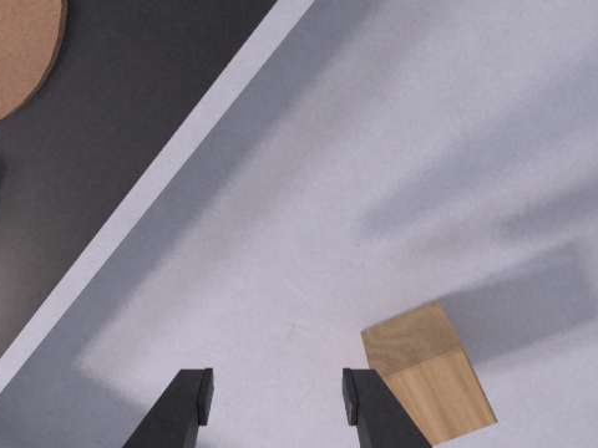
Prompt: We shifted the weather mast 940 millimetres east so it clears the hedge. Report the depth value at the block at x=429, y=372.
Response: ~149 millimetres

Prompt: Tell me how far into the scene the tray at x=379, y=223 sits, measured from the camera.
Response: ~162 millimetres

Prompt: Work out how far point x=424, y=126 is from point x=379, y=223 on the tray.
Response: ~34 millimetres

